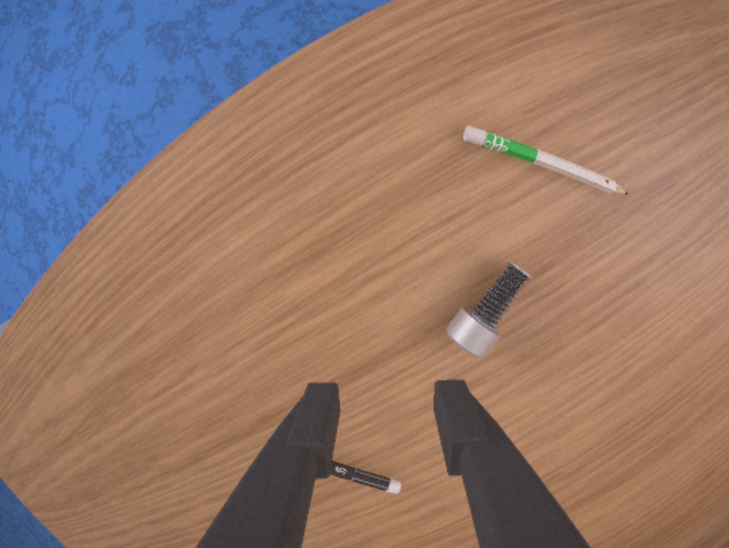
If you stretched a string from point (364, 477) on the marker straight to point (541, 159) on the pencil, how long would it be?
26.1cm
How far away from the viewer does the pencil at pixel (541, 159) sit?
21.7cm
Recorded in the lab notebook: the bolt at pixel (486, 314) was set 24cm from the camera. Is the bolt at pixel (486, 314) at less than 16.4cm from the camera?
nope
